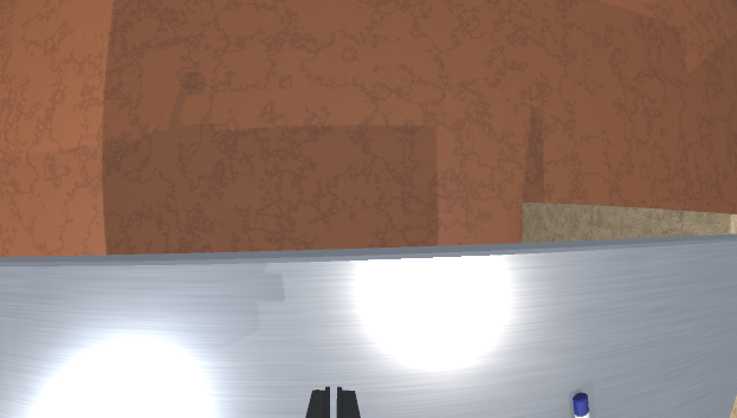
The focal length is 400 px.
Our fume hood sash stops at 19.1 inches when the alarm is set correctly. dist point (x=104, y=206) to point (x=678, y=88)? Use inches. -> 75 inches
